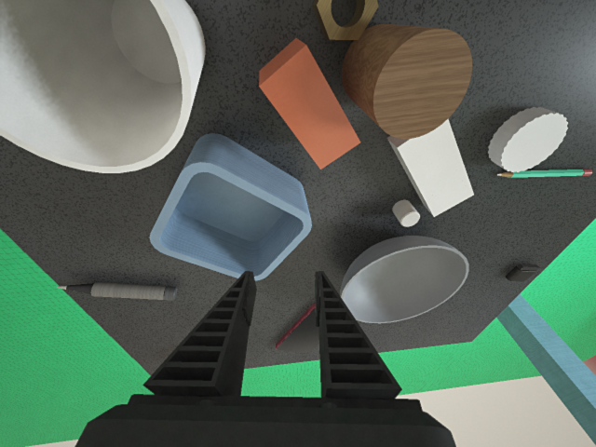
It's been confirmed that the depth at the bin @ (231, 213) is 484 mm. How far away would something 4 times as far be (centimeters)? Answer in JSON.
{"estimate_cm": 193.6}
